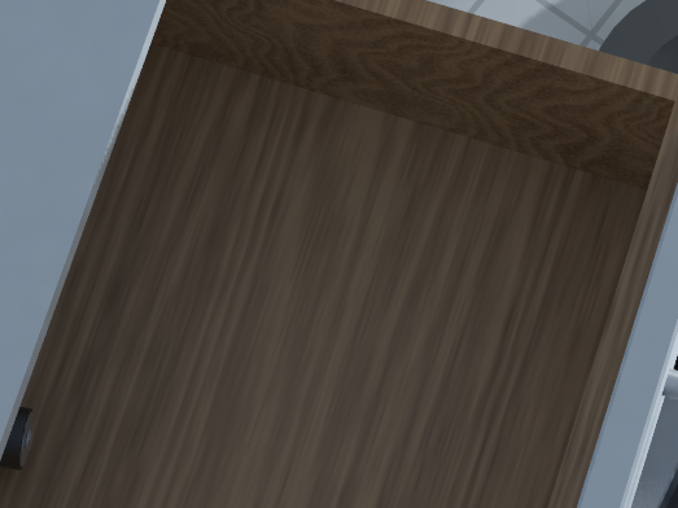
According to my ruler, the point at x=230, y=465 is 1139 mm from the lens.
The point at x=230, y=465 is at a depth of 1139 mm.
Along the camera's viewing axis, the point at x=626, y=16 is 1595 mm out.
